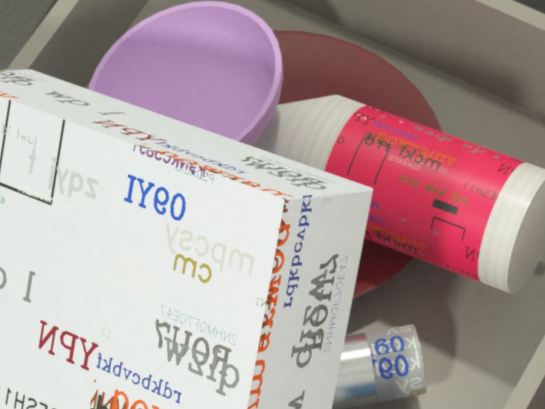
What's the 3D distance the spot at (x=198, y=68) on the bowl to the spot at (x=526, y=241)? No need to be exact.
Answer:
About 19 centimeters
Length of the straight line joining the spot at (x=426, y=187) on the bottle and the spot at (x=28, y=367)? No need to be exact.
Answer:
About 22 centimeters
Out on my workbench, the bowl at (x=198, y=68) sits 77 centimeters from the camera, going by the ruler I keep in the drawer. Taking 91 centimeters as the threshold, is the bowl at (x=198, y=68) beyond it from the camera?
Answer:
No
